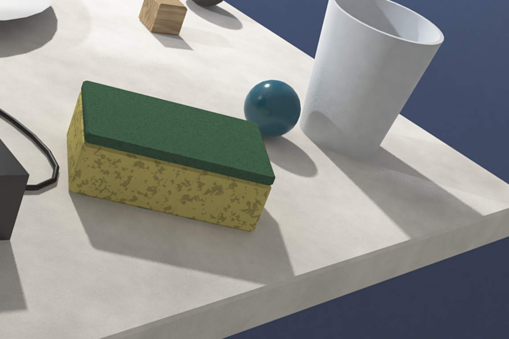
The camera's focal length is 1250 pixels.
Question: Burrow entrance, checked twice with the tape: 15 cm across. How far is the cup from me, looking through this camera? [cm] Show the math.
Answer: Physical size ≈ 7.2 cm
Edges: (315, 57), (410, 95)
Size in pixels = sqrt((410 - 315)^2 + (95 - 57)^2) = 102 px
Depth = focal length * physical size / size in pixels = 1250 * 7.2 / 102 = 88.2 cm
